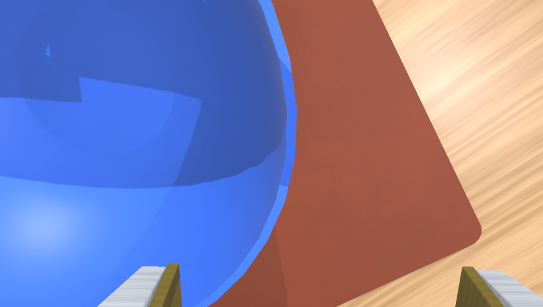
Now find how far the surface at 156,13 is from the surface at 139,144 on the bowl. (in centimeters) 6
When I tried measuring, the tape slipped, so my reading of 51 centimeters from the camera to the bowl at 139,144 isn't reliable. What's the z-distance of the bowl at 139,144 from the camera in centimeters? 21
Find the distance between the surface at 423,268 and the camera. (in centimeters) 24
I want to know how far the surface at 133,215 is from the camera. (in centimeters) 20
